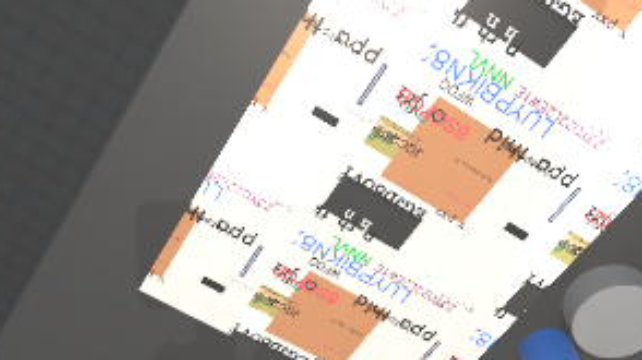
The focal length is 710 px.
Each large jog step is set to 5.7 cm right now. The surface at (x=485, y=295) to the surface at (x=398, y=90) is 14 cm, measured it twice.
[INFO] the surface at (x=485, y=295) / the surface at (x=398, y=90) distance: 14 cm
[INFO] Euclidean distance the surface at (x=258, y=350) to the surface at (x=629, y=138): 25 cm
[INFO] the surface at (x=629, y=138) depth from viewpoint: 38 cm
